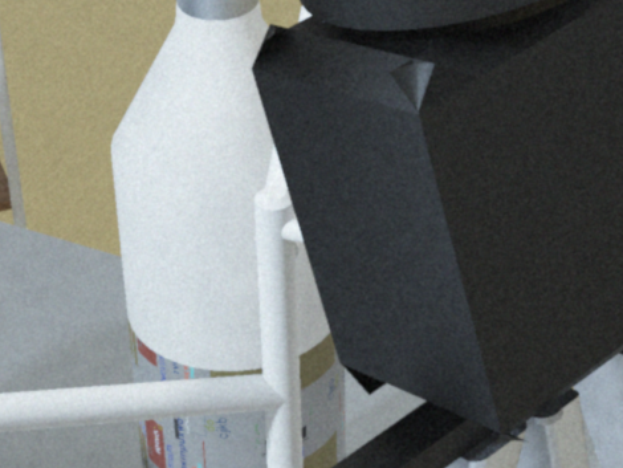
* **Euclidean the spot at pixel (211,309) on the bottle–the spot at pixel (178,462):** 87 mm
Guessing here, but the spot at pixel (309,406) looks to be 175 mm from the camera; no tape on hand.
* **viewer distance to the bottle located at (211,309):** 763 mm
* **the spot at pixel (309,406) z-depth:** 807 mm
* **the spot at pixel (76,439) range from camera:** 981 mm
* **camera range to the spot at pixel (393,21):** 268 mm
